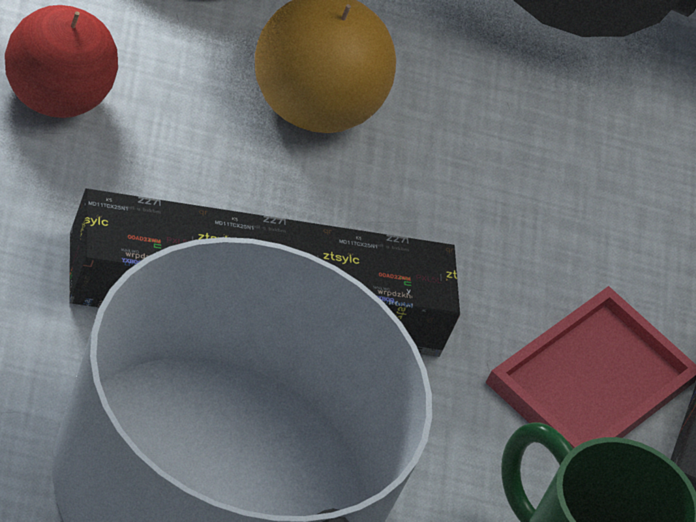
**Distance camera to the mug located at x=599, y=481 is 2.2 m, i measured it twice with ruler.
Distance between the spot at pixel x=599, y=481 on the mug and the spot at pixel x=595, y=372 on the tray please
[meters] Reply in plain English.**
Straight line: 0.16 m.

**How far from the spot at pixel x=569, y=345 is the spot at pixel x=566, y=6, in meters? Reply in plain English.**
Straight line: 0.25 m.

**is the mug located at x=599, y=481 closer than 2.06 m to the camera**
no

